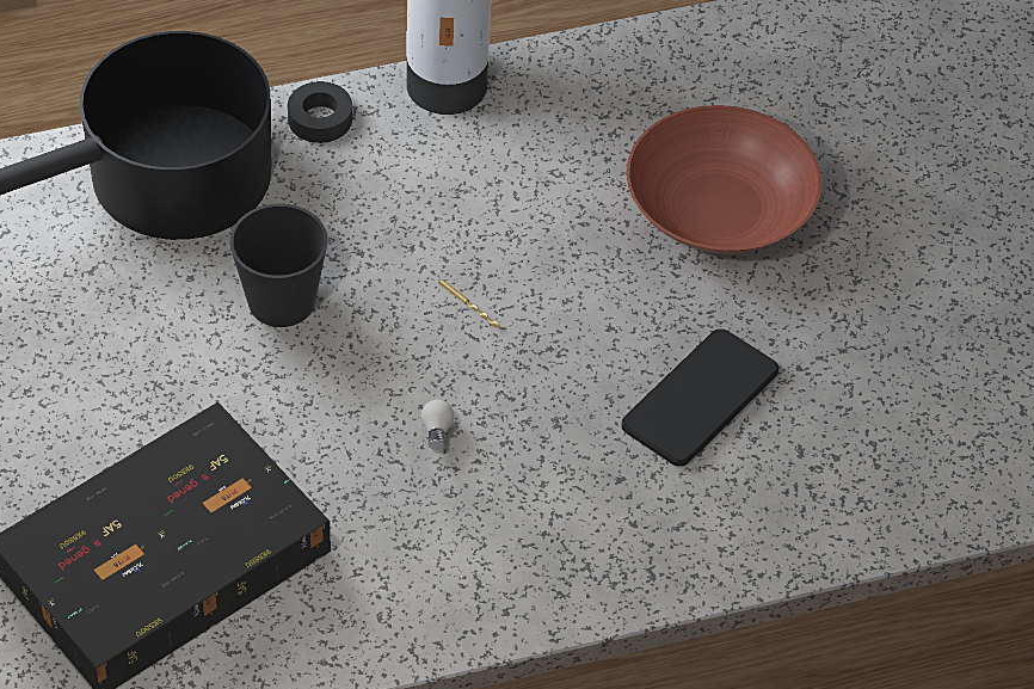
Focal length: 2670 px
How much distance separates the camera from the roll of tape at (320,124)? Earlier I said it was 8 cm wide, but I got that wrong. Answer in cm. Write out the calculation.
Actual size ~ 5.8 cm
Opposite edges: (288, 112), (351, 112)
Size in the image = 351 - 288 = 63 px
Depth = focal length * actual size / size in the image = 2670 * 5.8 / 63 = 245.8 cm
